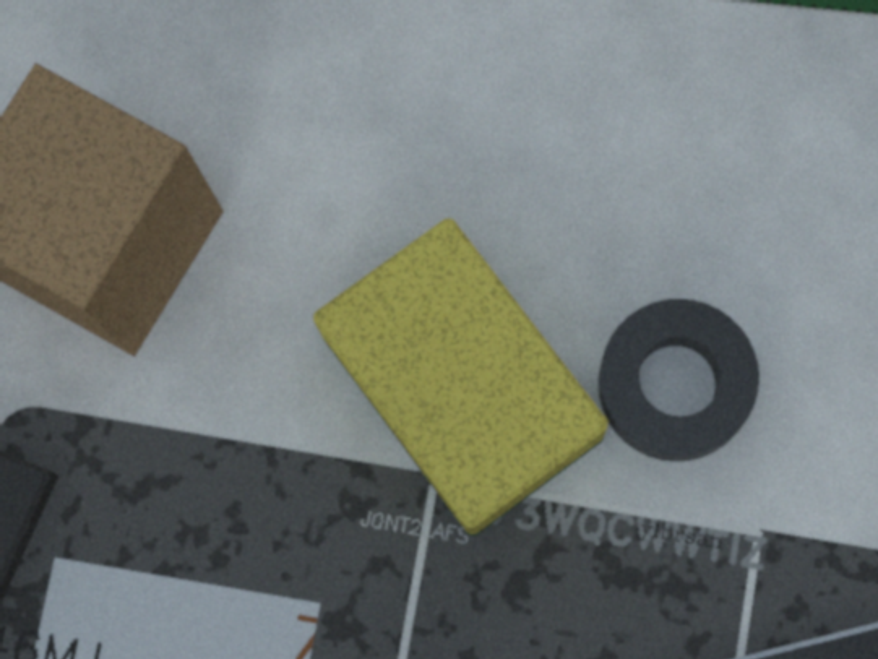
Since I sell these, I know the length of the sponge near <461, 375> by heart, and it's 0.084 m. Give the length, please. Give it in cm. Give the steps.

Real span = 8.4 cm (given)
Answer: 8.4 cm
